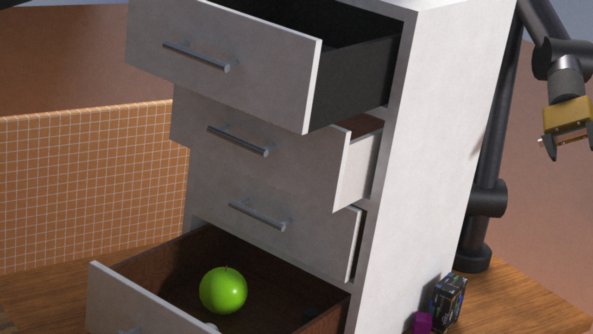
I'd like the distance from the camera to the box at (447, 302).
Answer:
Roughly 1.49 m
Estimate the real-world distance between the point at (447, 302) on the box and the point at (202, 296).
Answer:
Roughly 0.4 m
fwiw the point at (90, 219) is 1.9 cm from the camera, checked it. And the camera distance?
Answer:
1.9 cm can't be right. It looks like about 1.9 m.
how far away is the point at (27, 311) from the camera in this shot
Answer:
Roughly 1.41 m
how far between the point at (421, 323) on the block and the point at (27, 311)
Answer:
Roughly 0.63 m
